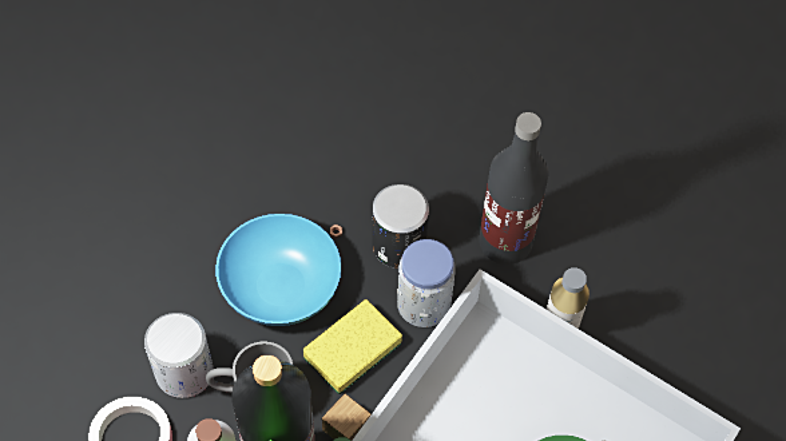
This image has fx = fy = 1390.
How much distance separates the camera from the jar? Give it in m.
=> 1.77
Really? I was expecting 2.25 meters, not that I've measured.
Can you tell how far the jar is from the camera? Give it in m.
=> 1.77
